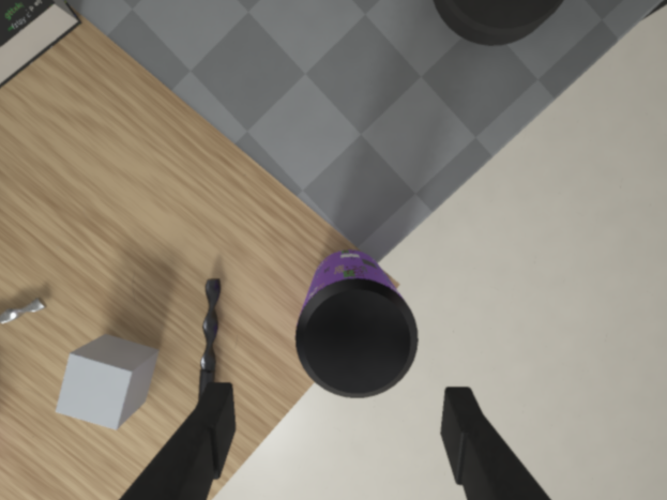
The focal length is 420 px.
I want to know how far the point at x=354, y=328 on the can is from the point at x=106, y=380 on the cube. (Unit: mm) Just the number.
194

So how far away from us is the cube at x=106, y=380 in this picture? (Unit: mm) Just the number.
273

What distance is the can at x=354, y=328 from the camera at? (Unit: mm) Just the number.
175

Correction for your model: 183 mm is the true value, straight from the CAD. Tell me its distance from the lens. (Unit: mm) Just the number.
183

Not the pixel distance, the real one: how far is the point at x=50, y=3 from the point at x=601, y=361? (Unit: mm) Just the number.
1554

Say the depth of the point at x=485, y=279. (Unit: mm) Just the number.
1297

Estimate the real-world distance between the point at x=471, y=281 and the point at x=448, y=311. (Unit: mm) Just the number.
118

